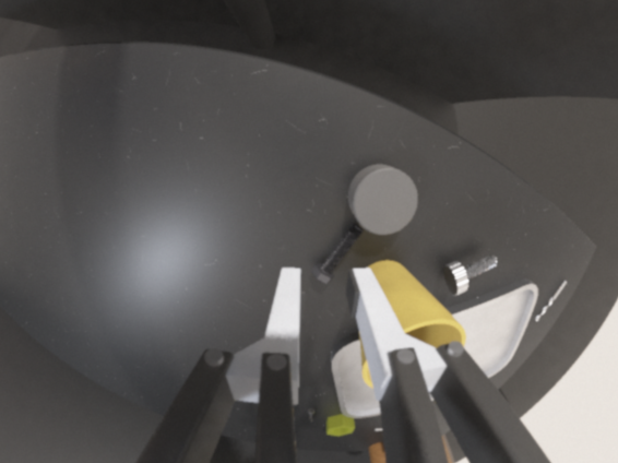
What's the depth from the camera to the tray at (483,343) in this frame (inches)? 10 inches.
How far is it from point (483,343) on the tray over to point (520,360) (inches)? 6.9 inches.
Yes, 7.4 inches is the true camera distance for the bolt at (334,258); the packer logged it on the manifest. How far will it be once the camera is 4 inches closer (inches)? 3.4 inches.
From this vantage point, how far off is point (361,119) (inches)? 6.3 inches.
